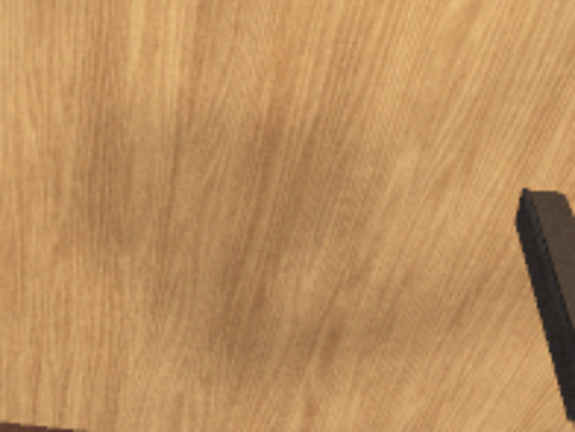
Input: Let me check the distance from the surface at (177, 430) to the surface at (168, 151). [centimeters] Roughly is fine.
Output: Approx. 33 centimetres.
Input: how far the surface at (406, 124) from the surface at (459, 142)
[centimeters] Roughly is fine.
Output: Approx. 4 centimetres.
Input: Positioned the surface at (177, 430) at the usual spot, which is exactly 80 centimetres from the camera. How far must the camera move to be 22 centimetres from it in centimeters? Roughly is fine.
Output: 58 centimetres.
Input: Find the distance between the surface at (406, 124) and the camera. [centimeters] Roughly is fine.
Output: Approx. 55 centimetres.
